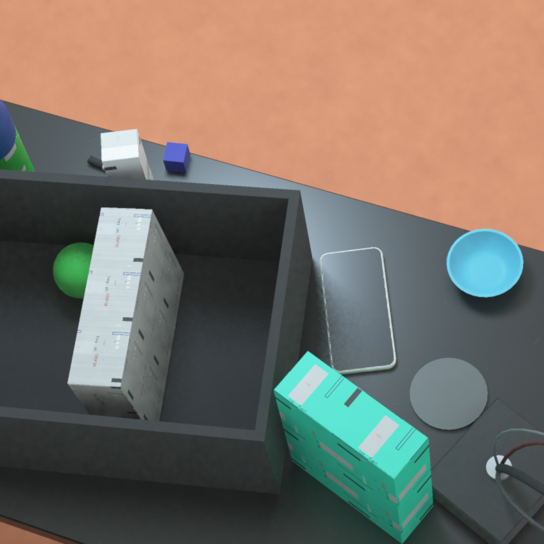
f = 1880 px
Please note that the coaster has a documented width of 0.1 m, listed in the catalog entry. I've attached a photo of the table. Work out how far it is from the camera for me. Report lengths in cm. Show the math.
True span ~ 10.0 cm (your figure)
Edges: (409, 394), (486, 394)
Apparent span = 486 - 409 = 77 px
Depth = focal length * true span / apparent span = 1880 * 10.0 / 77 = 244.2 cm
